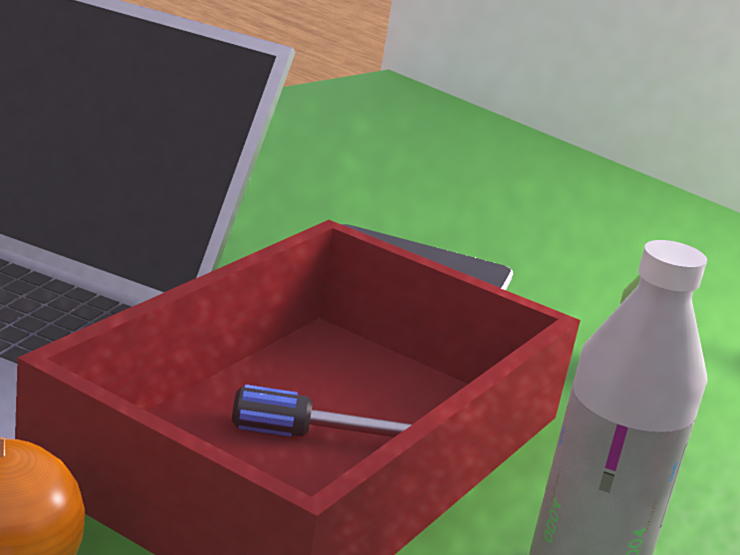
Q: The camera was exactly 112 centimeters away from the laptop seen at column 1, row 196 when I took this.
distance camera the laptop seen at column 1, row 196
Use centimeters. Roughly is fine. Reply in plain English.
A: The laptop seen at column 1, row 196 has a depth from the camera of 112 centimeters.
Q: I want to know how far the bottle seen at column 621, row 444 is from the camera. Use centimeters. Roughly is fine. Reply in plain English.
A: Seen from the camera, the bottle seen at column 621, row 444 lies at a depth of 75 centimeters.
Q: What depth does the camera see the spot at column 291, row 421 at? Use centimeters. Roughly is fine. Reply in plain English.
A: In camera coordinates, the spot at column 291, row 421 has a depth of 92 centimeters.
